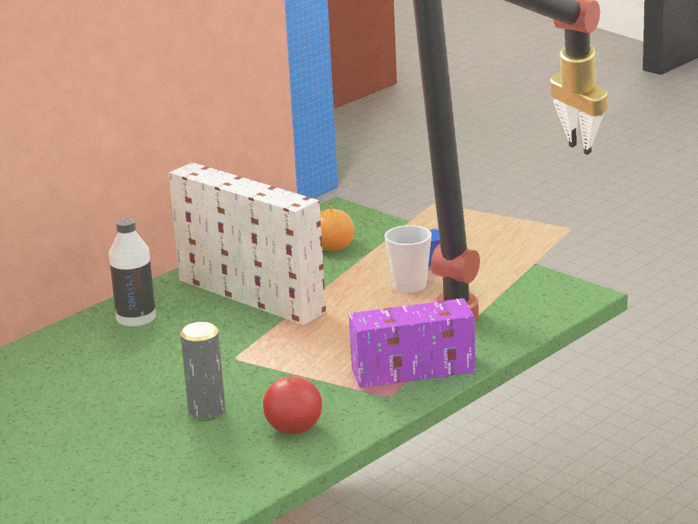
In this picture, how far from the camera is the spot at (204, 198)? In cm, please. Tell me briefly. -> 278 centimeters.
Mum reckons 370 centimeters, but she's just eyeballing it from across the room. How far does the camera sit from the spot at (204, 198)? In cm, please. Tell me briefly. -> 278 centimeters or so.
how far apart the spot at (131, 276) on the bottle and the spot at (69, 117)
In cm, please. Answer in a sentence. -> My estimate is 31 centimeters.
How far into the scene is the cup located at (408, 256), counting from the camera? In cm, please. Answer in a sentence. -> I'd estimate 278 centimeters.
